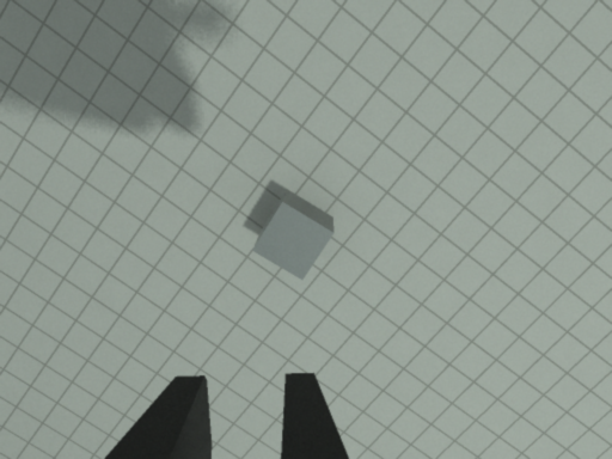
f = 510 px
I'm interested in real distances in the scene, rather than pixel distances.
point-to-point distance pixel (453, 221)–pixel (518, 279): 5 centimetres
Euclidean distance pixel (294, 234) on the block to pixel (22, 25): 18 centimetres
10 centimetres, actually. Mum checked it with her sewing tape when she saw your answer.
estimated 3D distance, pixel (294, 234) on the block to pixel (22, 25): 10 centimetres
